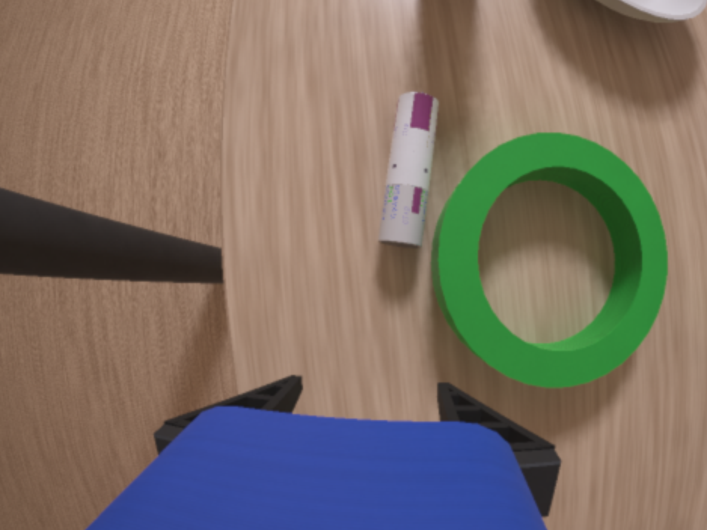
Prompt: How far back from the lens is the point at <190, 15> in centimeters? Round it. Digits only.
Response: 118

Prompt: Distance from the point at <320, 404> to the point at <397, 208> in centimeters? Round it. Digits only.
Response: 9

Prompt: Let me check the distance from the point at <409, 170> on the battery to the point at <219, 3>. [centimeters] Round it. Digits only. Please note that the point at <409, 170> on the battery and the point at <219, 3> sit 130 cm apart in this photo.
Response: 130

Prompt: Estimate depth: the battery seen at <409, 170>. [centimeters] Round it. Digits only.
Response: 15

